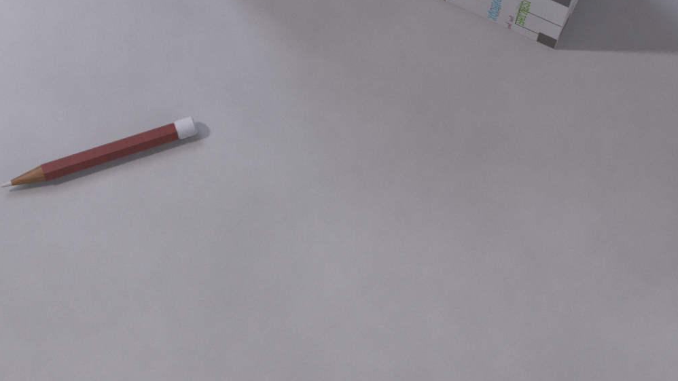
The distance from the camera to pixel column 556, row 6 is 82.8 centimeters.
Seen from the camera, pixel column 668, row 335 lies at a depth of 81 centimeters.
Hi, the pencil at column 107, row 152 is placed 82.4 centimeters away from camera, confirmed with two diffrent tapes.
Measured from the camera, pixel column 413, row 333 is 80.5 centimeters away.
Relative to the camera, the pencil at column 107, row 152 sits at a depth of 82.4 centimeters.
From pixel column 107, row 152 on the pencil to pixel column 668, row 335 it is 28.6 centimeters.
